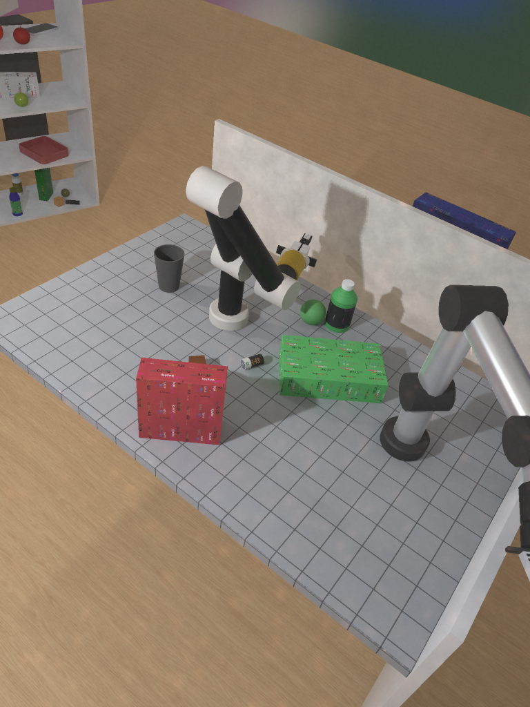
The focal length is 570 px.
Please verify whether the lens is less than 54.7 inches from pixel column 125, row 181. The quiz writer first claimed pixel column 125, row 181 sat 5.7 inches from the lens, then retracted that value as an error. nope
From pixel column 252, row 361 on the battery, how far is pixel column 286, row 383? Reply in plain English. Measured in 3D, the distance from pixel column 252, row 361 on the battery to pixel column 286, row 383 is 4.3 inches.
